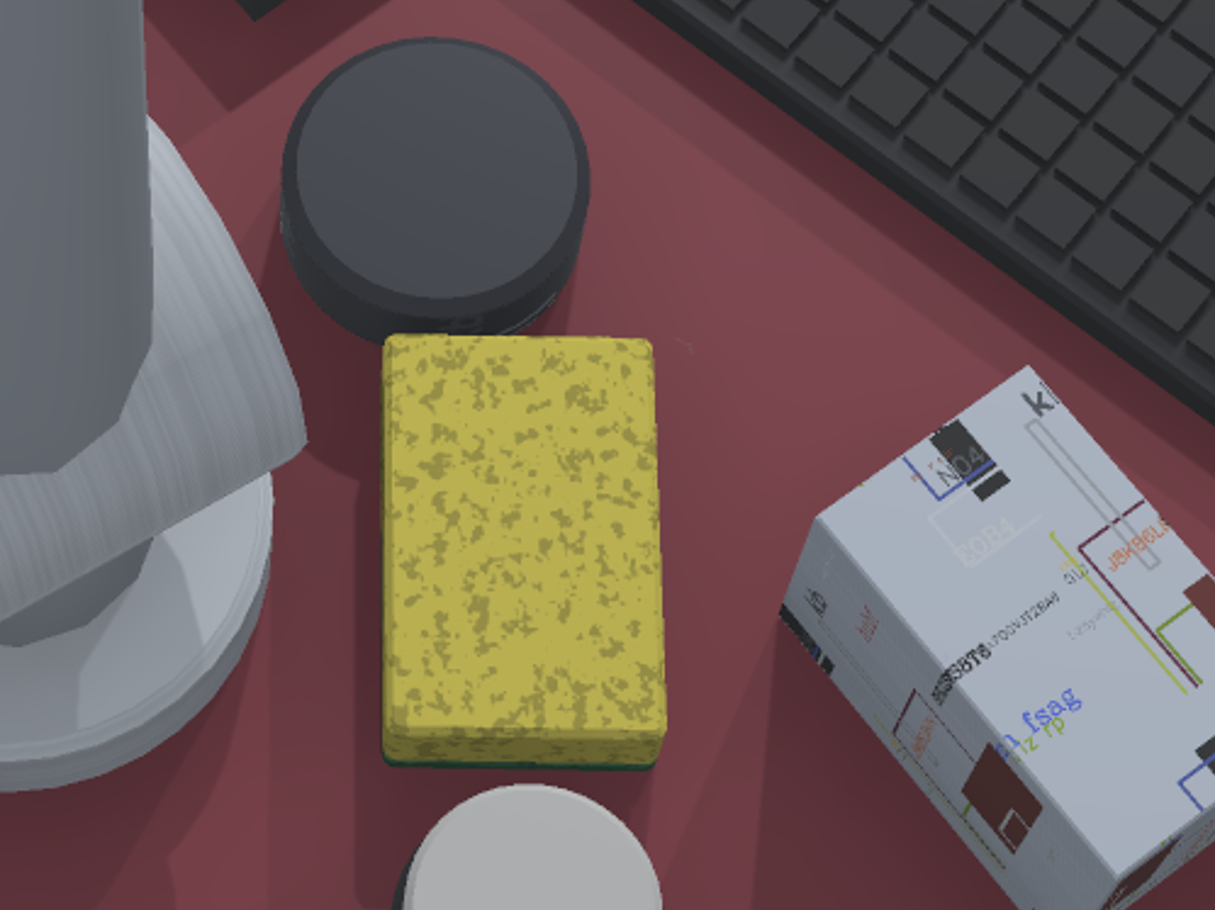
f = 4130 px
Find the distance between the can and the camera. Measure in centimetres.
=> ~112.9 cm
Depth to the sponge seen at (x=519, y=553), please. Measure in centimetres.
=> ~108.5 cm
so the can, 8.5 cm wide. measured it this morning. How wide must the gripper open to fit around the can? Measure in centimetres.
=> 8.5 cm
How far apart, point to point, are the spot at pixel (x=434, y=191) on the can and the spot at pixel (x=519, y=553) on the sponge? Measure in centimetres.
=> ~10.5 cm
